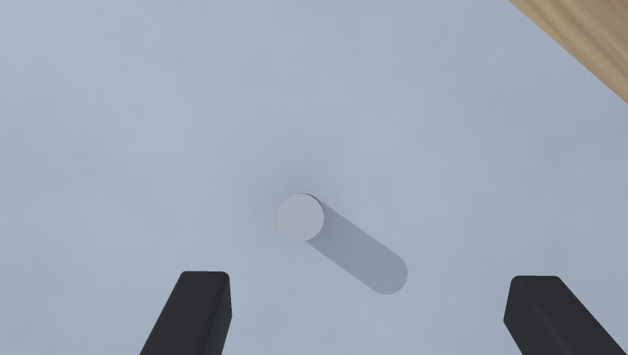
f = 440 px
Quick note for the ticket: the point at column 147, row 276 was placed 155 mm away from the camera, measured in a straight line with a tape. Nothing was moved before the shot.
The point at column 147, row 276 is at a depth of 155 mm.
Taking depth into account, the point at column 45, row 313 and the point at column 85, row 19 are 105 mm apart.
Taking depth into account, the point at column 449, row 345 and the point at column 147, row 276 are 108 mm apart.
